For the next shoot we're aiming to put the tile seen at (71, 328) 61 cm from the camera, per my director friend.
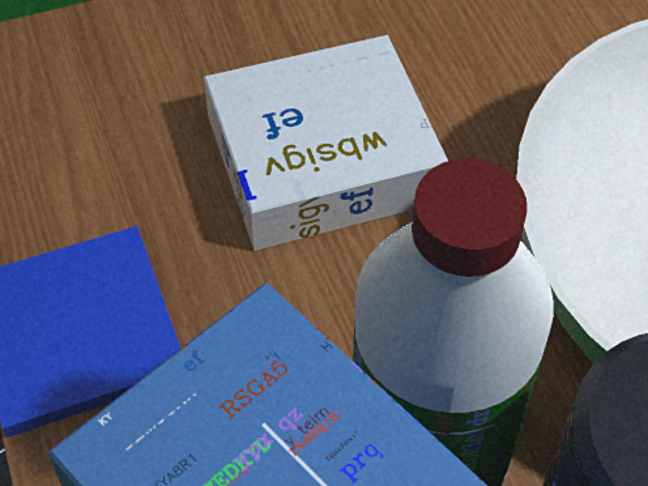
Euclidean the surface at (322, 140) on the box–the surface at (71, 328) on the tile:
12.5 cm.
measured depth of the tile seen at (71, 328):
47.2 cm.
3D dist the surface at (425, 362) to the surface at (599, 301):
15.7 cm.
